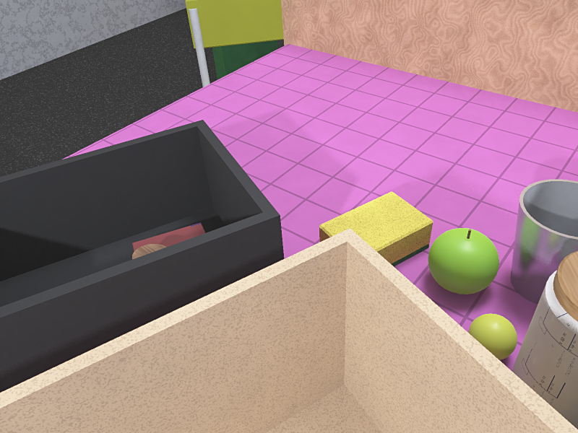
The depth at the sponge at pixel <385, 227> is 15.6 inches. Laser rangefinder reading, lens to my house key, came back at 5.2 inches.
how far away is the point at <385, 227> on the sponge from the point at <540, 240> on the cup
4.5 inches
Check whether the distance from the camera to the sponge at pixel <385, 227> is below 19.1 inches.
yep
